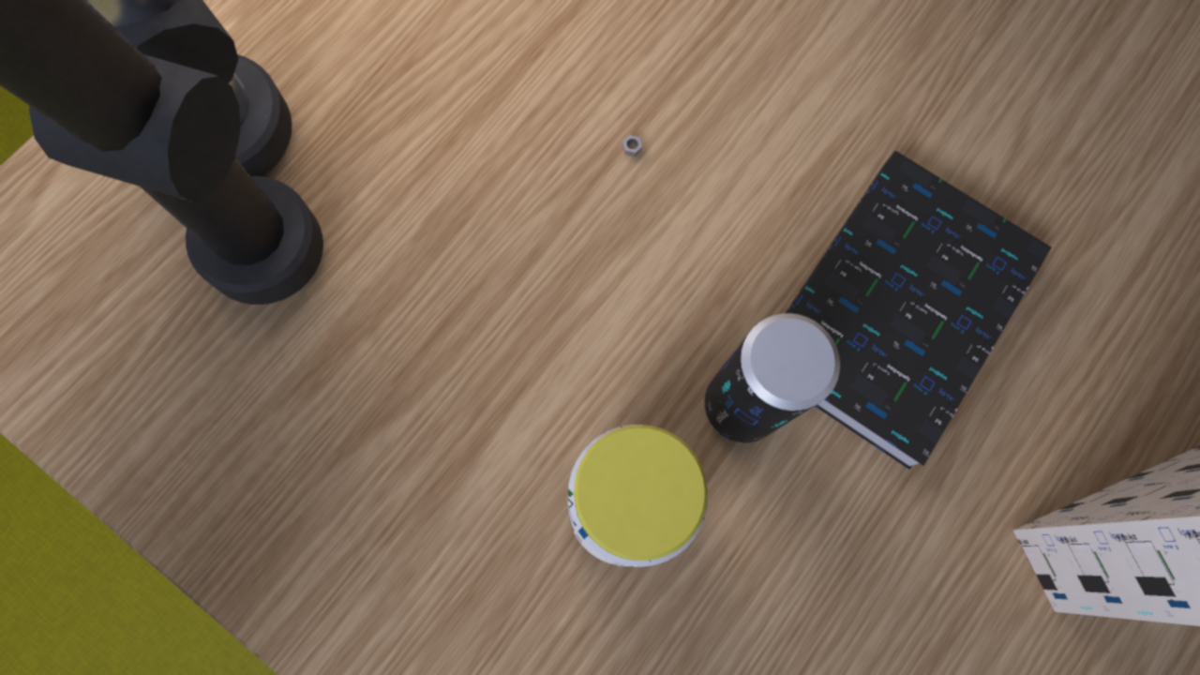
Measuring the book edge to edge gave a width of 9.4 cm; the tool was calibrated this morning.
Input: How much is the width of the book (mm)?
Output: 94 millimeters
